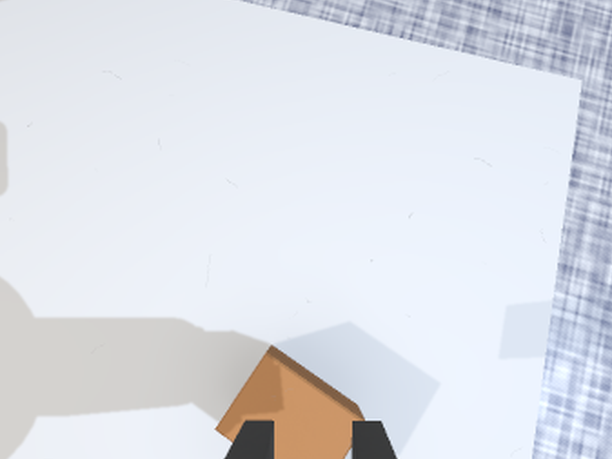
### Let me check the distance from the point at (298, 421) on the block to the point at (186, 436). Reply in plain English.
In the real scene, the point at (298, 421) on the block and the point at (186, 436) are separated by 5.4 cm, point to point.

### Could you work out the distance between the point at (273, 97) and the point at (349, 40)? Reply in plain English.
The straight-line distance between the point at (273, 97) and the point at (349, 40) is 4.5 cm.

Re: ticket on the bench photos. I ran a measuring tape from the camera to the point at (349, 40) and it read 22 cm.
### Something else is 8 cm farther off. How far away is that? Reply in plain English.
Going by the figure you gave, it's 30 cm.

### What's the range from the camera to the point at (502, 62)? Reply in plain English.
In camera coordinates, the point at (502, 62) has a depth of 21.8 cm.

